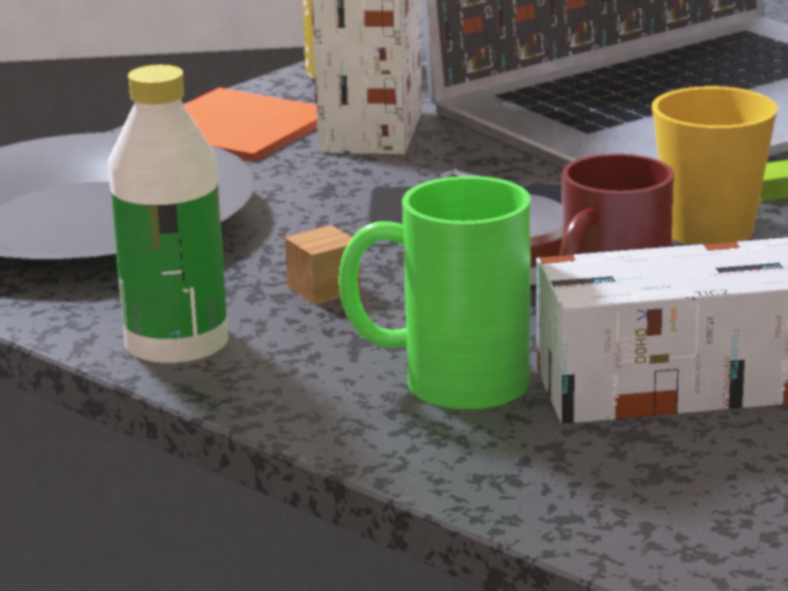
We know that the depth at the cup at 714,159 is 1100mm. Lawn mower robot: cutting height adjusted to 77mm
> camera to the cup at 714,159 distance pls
1100mm
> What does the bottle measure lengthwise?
146mm
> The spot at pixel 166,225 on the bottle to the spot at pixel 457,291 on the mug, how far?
149mm
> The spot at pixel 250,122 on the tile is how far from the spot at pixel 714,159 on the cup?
346mm
